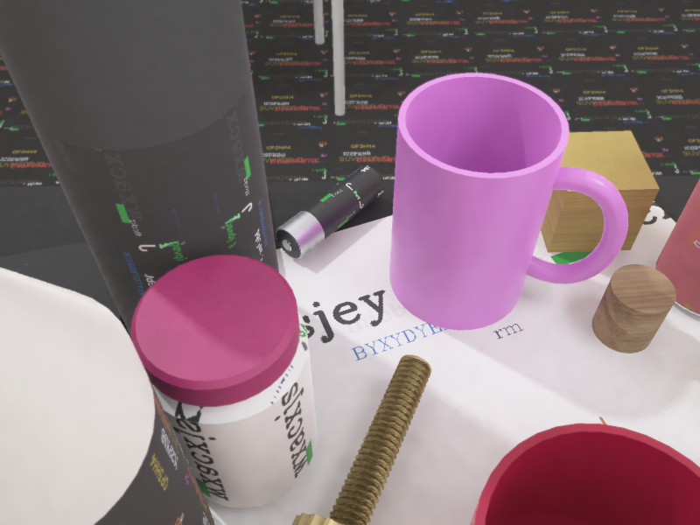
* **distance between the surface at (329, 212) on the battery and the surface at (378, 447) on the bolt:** 14.4 centimetres
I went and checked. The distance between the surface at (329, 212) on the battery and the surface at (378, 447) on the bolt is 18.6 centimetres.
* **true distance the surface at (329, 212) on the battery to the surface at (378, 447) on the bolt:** 18.6 centimetres
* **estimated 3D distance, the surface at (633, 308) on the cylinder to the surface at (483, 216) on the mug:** 11.6 centimetres
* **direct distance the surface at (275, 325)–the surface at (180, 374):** 4.4 centimetres
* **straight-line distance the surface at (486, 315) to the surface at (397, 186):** 10.6 centimetres
